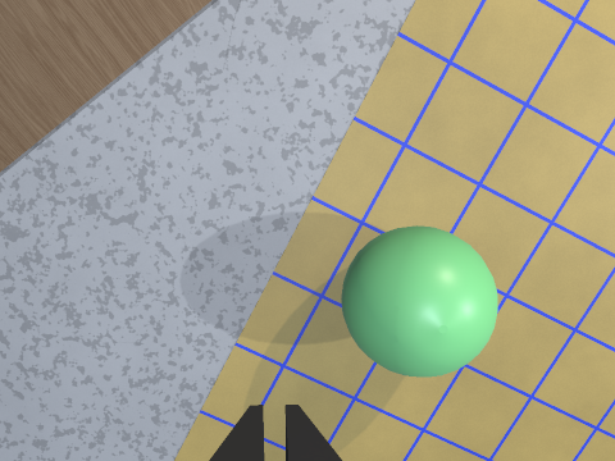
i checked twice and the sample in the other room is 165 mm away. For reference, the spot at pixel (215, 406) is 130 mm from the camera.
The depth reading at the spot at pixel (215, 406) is 130 mm.
